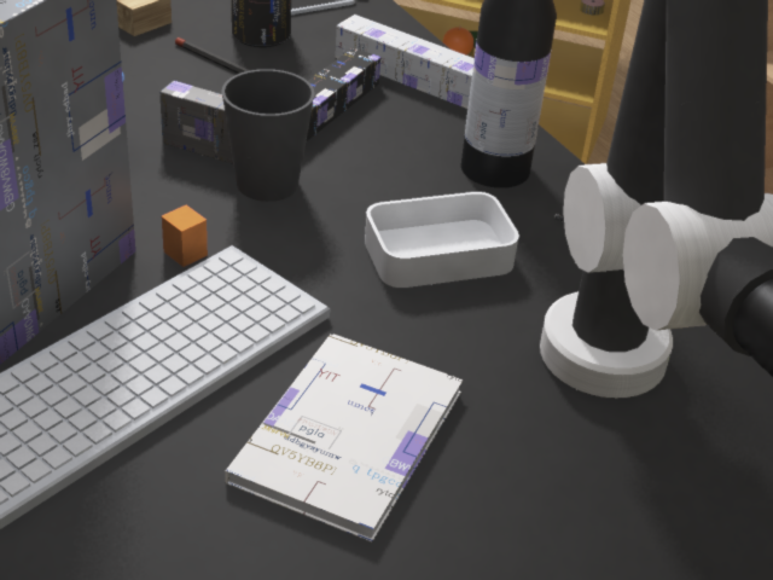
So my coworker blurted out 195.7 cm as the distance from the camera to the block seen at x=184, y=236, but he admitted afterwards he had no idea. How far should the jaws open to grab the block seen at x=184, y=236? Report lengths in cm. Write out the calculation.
Depth ≈ 112.9 cm
Endpoints: (163, 237), (206, 234)
Size in pixels = sqrt((206 - 163)^2 + (237 - 234)^2) = 43 px
Focal length ≈ 1200 px
Real size = depth * size in pixels / focal length = 112.9 * 43 / 1200 = 4.0 cm
